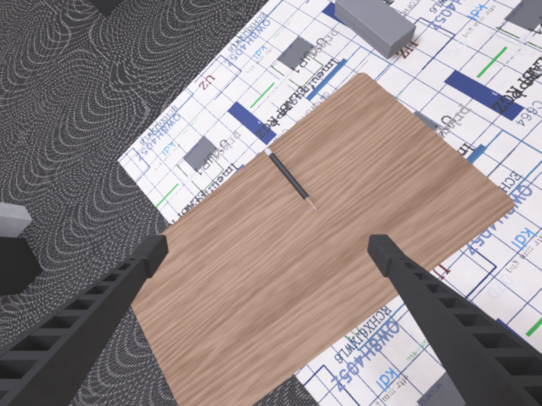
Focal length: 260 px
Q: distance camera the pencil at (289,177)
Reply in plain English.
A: Roughly 32.2 centimetres.
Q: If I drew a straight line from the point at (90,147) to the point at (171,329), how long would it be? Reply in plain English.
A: 129.4 centimetres
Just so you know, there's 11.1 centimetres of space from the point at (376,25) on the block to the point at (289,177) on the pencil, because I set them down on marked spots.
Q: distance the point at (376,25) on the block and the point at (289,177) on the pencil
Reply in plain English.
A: Straight line: 11.1 centimetres.
